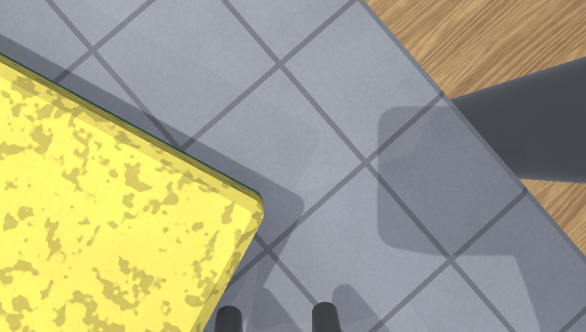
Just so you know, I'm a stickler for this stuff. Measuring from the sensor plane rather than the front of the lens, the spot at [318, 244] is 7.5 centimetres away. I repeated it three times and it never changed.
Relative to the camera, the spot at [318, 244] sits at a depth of 7.5 centimetres.
